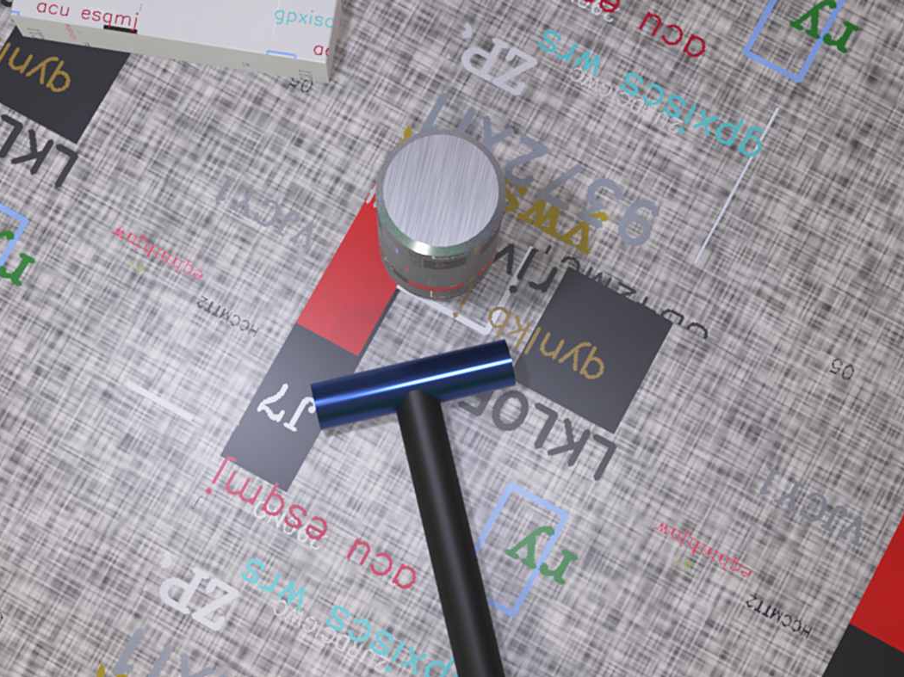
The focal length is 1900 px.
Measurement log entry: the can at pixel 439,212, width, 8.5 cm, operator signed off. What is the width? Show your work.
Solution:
Actual size ~ 8.5 cm (given)
Answer: 8.5 cm
